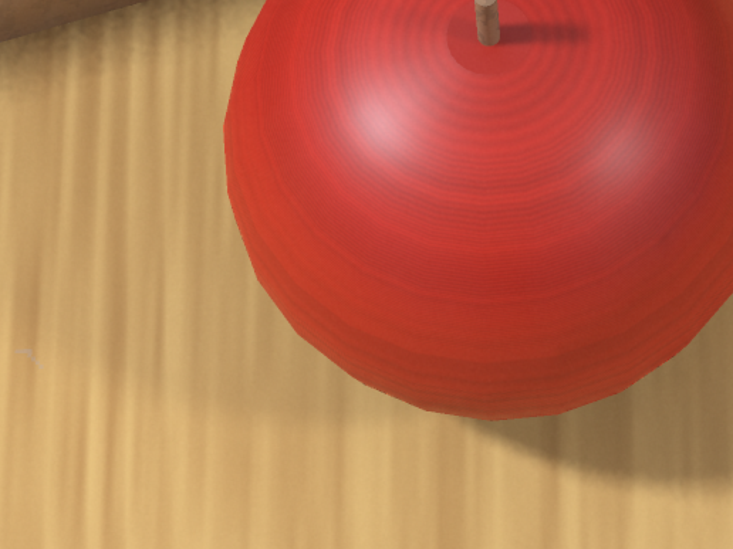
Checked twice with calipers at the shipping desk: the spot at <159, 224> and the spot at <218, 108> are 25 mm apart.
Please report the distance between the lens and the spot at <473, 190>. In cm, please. 51.2
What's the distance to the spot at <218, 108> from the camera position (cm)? 60.8
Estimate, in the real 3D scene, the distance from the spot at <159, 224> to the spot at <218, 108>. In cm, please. 2.5
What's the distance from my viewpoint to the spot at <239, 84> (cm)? 54.2
